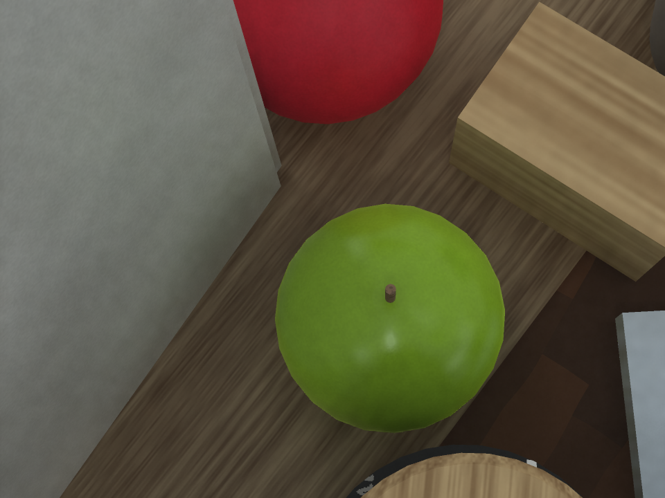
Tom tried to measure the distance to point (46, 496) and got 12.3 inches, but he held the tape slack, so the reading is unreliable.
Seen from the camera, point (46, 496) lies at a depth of 11.5 inches.
